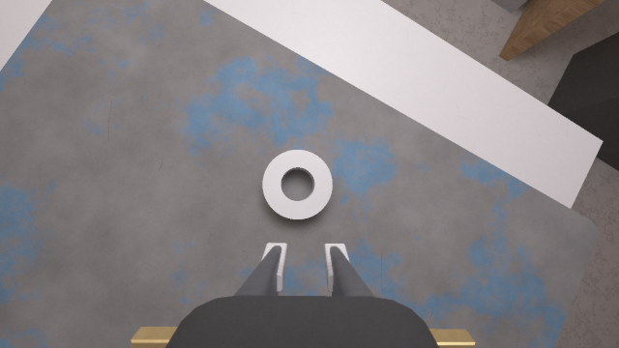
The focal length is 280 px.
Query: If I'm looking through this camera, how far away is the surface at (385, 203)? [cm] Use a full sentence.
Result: The range from the camera to the surface at (385, 203) is 28.9 centimeters.
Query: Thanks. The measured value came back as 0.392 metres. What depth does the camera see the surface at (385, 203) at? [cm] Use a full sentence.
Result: Seen from the camera, the surface at (385, 203) lies at a depth of 39.2 centimeters.
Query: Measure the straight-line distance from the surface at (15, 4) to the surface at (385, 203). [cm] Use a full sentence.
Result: In the real scene, the surface at (15, 4) and the surface at (385, 203) are separated by 57.1 centimeters, point to point.
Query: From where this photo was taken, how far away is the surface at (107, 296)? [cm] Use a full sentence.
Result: The surface at (107, 296) has a depth from the camera of 35.4 centimeters.
